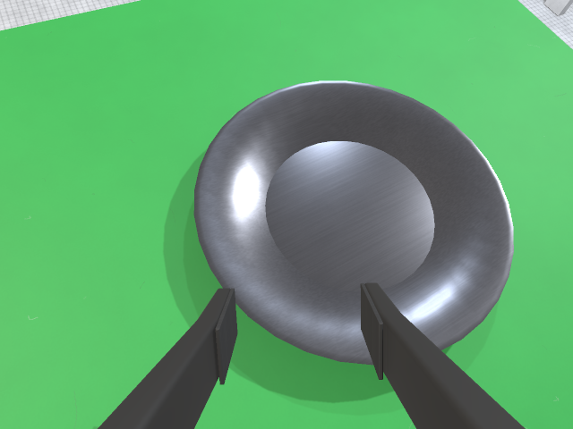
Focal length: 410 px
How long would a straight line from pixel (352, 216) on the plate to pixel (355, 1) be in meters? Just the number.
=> 0.193
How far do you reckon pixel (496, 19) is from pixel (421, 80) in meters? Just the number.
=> 0.104
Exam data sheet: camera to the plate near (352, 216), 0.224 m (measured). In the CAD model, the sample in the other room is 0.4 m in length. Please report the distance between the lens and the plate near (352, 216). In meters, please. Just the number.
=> 0.224
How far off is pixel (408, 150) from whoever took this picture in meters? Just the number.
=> 0.245
